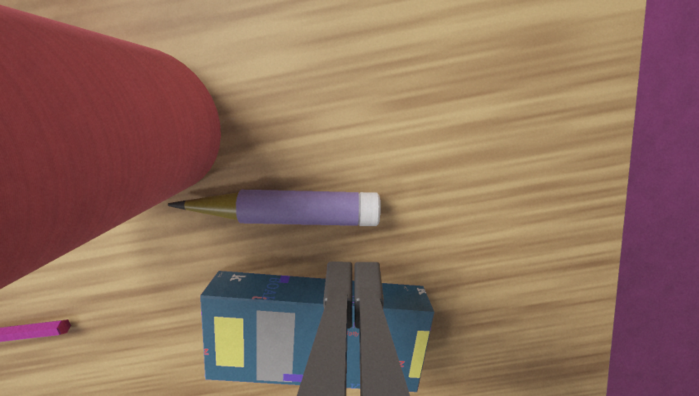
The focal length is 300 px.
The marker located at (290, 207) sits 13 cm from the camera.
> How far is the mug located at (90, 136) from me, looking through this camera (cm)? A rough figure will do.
7 cm
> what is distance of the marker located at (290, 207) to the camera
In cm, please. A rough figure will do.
13 cm
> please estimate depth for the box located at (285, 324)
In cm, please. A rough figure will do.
14 cm
